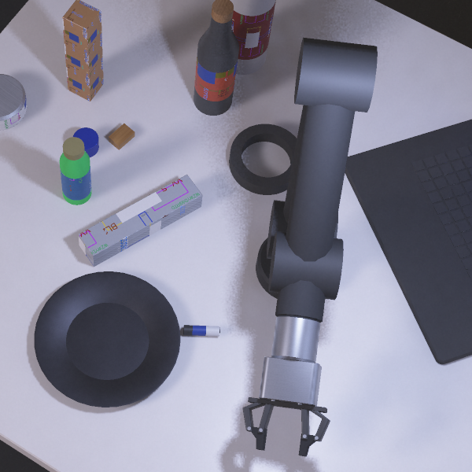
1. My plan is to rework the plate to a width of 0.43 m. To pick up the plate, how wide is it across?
0.2 m, roughly.
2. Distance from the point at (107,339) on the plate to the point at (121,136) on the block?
Approximately 0.33 m.
